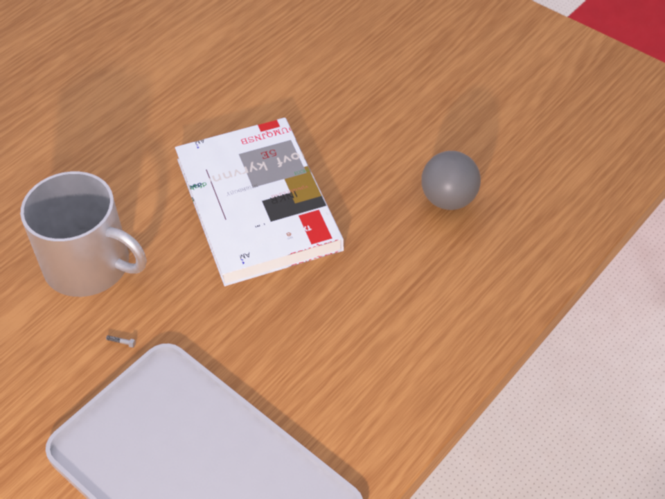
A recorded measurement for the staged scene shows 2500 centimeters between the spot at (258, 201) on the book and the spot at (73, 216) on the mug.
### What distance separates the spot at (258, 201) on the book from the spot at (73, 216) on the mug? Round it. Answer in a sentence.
It looks closer to 19 centimeters, so I'd double-check that 2500 centimeters.

